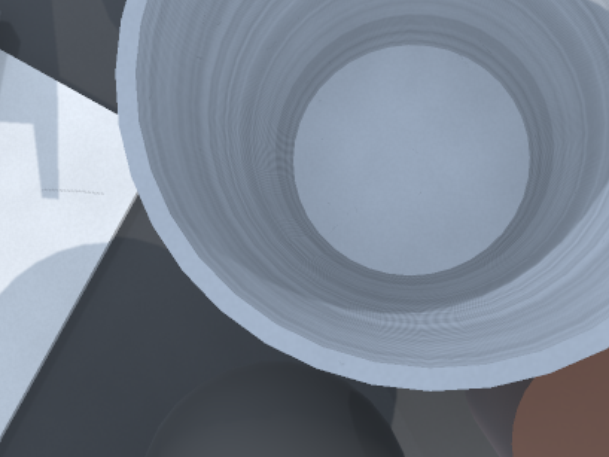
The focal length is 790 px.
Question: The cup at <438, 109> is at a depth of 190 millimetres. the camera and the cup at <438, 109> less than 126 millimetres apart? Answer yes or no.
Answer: no

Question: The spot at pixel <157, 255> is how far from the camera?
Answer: 198 millimetres

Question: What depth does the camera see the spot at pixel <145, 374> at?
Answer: 197 millimetres

